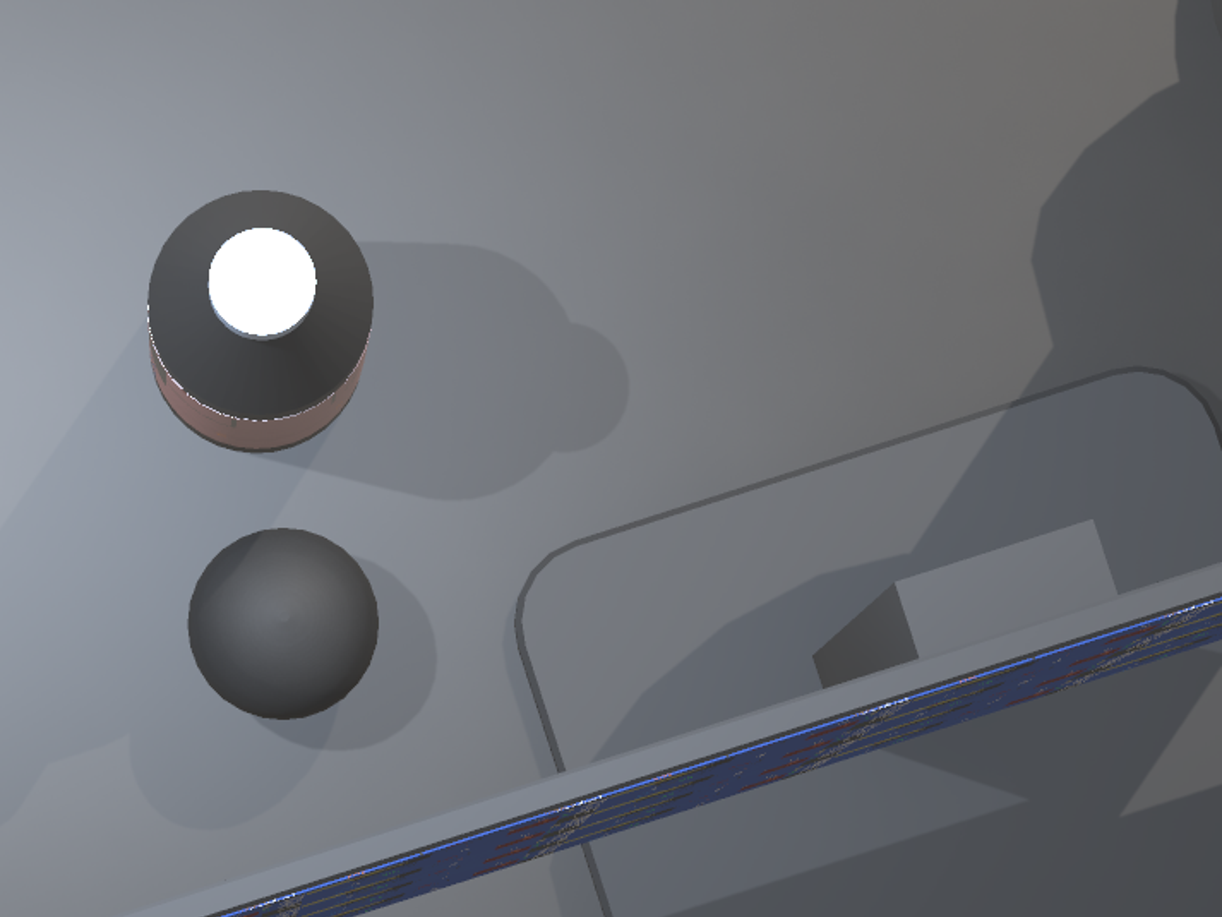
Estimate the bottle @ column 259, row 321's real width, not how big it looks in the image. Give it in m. roughly 0.06m
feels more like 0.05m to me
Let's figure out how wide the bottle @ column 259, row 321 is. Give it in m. roughly 0.06m
